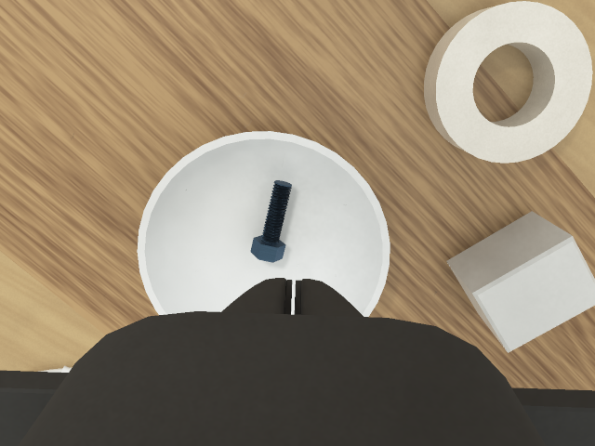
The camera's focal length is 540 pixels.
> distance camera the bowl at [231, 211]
About 9.3 inches.
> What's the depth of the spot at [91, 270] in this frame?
About 9.7 inches.
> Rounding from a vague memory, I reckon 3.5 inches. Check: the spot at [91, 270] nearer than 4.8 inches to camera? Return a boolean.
False
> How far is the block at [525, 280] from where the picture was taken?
About 8.3 inches.
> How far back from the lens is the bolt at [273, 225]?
About 8.9 inches.
